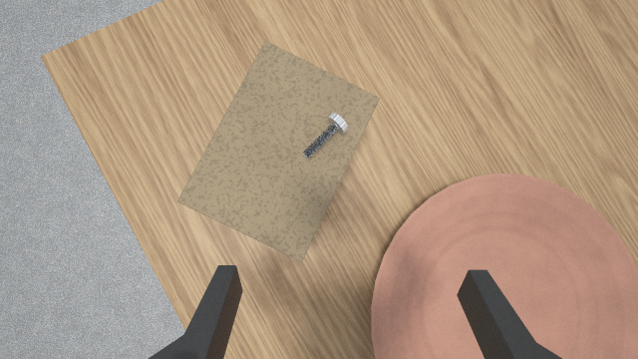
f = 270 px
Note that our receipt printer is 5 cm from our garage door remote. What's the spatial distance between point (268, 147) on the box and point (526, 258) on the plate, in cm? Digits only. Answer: 27
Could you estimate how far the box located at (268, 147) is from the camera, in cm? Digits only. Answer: 17.5
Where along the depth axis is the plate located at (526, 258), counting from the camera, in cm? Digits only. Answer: 26.6
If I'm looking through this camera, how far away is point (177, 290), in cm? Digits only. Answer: 24.5
